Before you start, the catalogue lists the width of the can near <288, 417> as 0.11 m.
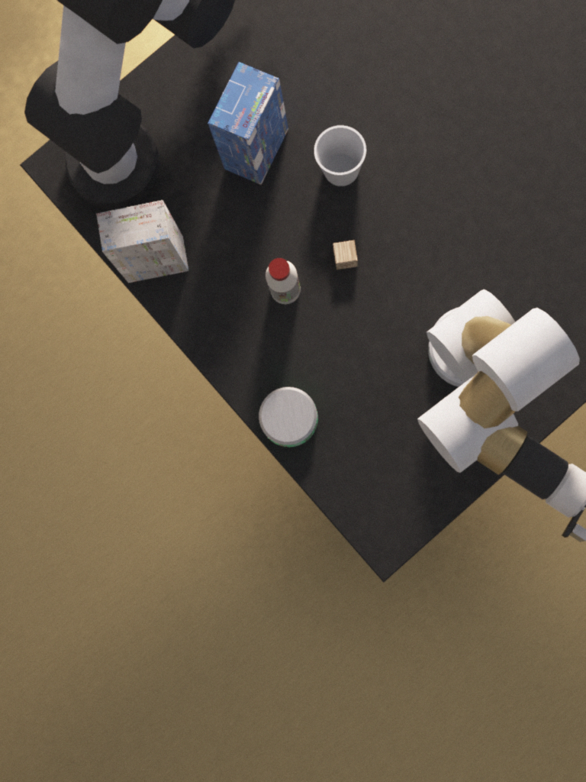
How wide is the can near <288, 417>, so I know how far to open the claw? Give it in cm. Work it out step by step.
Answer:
Physical size ≈ 11.0 cm, as given
There's nothing to calculate: the width is 11.0 cm.
